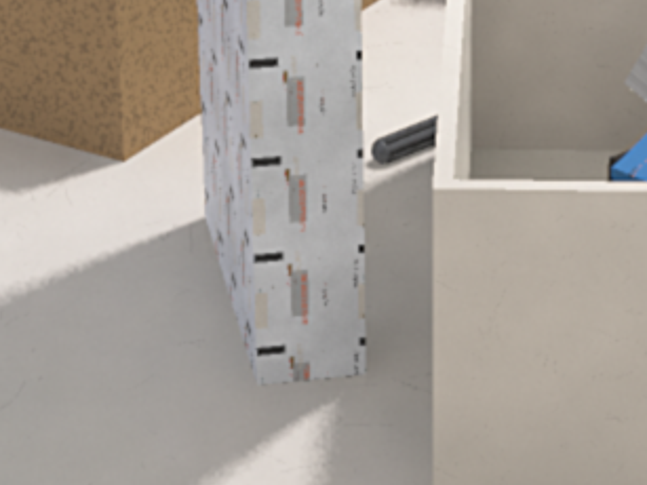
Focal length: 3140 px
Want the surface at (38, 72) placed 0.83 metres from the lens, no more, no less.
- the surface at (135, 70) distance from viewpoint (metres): 1.78
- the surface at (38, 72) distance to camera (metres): 1.8
